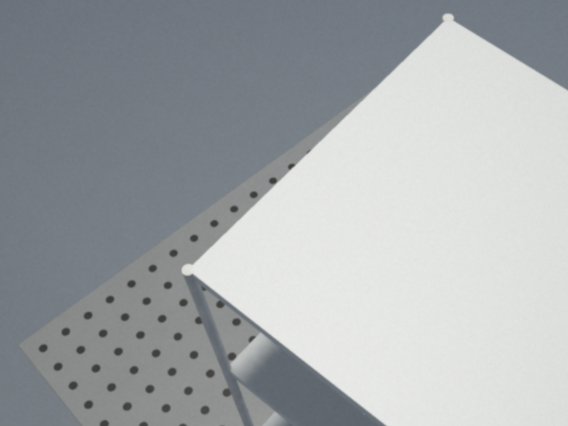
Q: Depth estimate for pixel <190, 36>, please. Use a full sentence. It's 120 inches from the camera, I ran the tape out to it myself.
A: Pixel <190, 36> sits 120 inches from the camera.
